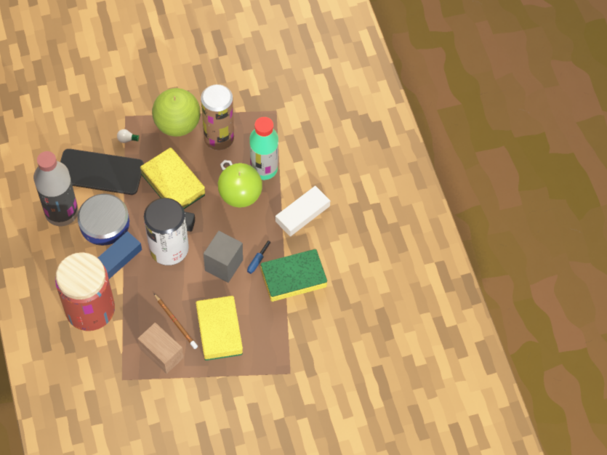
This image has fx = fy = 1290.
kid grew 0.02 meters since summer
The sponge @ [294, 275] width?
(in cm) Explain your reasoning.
Distance from the camera ≈ 211.5 cm
Edge pixels: (289, 256), (299, 294)
Size in pixels = √((299 − 289)² + (294 − 256)²) = 39 px
Physical size = distance from the camera × size in pixels / focal length = 211.5 × 39 / 1290 = 6.4 cm
